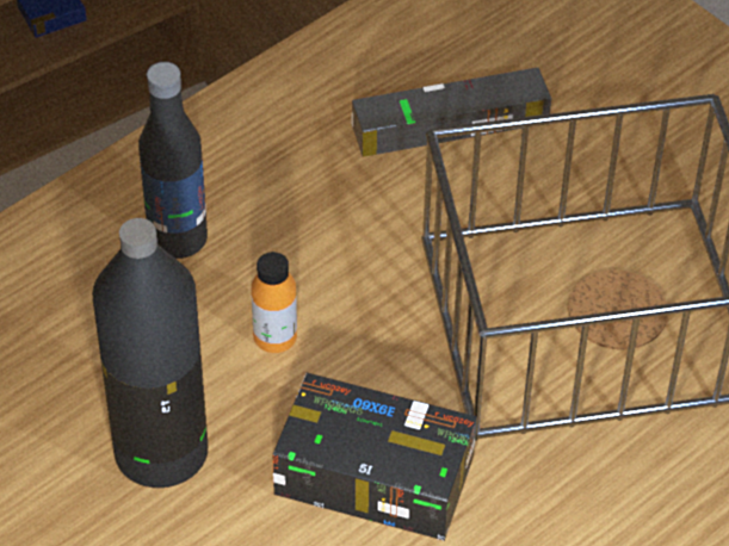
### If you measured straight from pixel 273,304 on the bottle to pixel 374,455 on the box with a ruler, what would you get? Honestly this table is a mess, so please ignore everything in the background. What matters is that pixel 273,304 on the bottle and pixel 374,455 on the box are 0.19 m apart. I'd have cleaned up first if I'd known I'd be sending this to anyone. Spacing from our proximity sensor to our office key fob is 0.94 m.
0.19 m

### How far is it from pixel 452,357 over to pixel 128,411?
0.34 m

